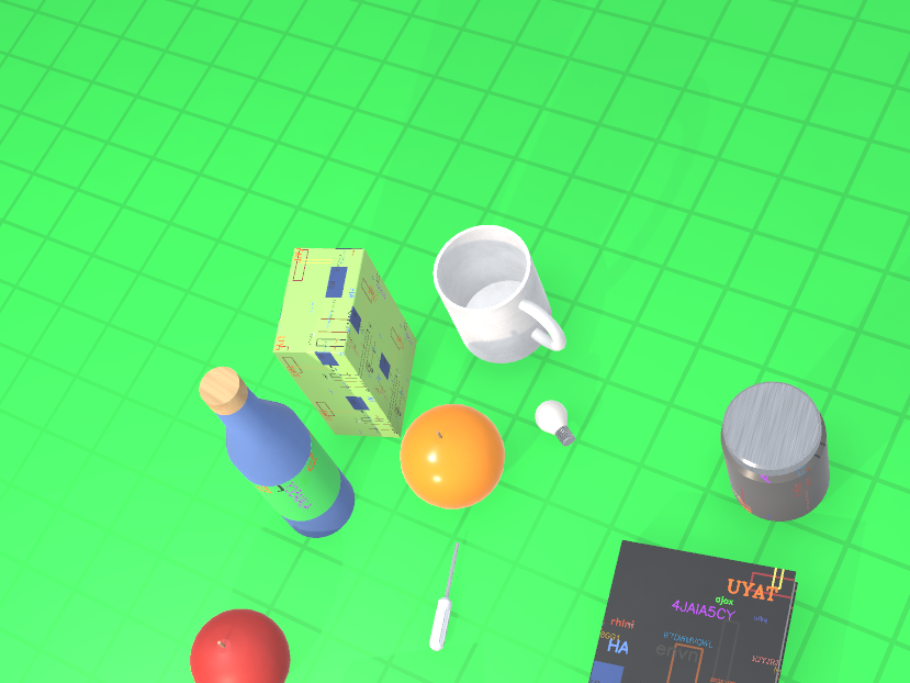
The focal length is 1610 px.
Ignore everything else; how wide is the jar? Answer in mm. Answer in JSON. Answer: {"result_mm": 71}
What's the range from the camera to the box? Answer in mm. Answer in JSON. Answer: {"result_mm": 1201}
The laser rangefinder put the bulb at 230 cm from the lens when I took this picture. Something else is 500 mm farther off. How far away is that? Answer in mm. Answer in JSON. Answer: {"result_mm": 2800}
